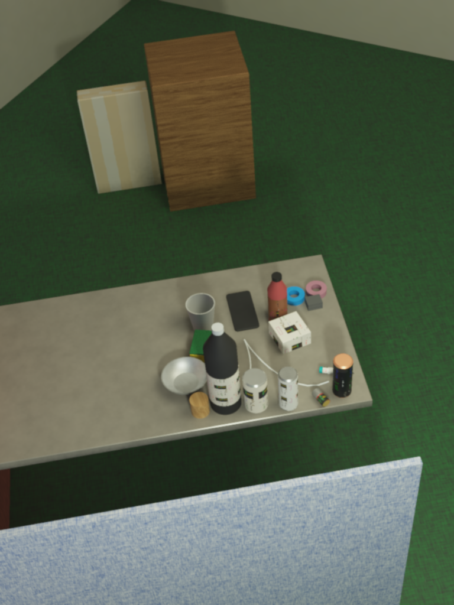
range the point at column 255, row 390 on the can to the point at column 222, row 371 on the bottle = 0.12 m
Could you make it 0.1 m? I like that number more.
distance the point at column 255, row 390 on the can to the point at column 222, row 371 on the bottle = 0.12 m
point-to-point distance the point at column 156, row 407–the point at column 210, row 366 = 0.26 m
